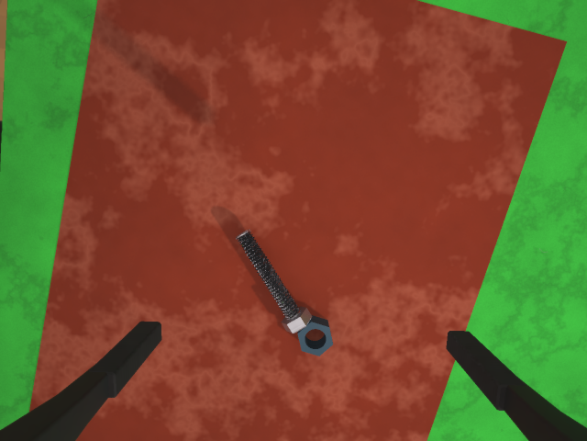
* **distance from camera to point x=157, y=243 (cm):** 20.3
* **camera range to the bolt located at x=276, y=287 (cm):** 19.4
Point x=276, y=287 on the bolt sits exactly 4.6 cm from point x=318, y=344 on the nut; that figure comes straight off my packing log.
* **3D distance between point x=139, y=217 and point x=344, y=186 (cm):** 12.3
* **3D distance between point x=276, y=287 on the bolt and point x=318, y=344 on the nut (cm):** 4.6
